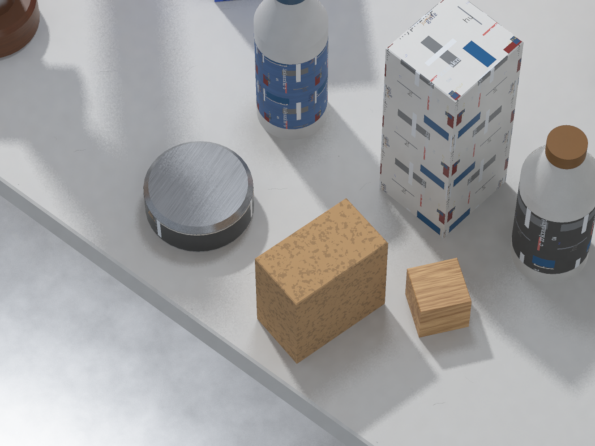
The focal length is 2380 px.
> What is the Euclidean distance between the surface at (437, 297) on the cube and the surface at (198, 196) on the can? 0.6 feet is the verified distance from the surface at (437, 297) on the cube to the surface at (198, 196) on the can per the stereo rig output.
0.6 feet
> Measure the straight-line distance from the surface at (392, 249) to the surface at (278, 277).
about 0.4 feet
